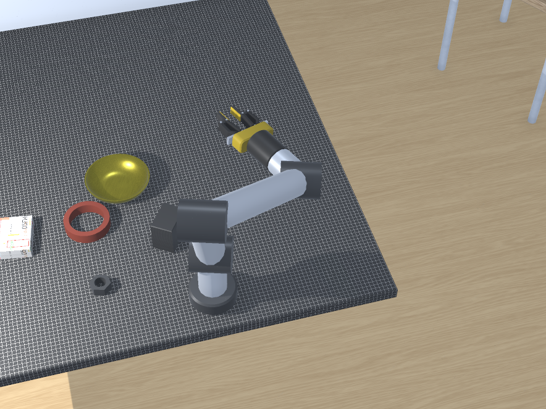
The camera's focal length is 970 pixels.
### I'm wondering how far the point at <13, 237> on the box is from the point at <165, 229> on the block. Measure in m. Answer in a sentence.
The vector from the point at <165, 229> on the block to the point at <13, 237> on the box has a length of 0.33 m.

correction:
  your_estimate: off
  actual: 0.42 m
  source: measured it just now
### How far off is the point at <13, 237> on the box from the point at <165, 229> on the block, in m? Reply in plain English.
Straight-line distance, the point at <165, 229> on the block to the point at <13, 237> on the box: 0.42 m.

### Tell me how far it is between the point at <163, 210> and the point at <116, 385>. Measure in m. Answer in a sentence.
A straight line from the point at <163, 210> to the point at <116, 385> would be 0.91 m long.

